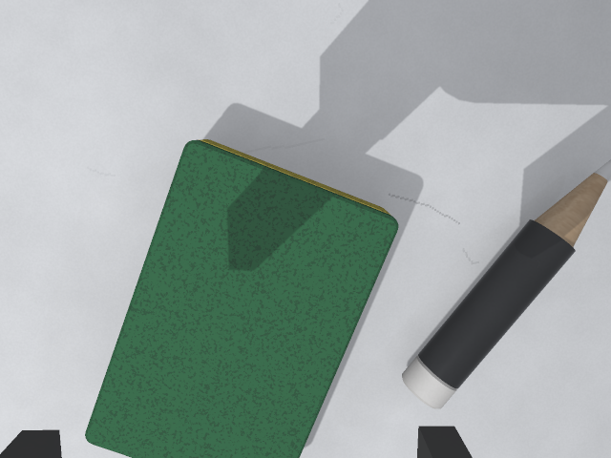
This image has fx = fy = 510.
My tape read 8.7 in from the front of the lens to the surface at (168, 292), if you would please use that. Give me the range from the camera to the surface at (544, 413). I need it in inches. 10.6 in from the camera.
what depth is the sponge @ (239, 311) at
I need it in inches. It's 8.8 in away.
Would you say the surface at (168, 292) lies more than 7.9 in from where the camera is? yes
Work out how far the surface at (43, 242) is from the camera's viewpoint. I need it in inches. That's 9.8 in.
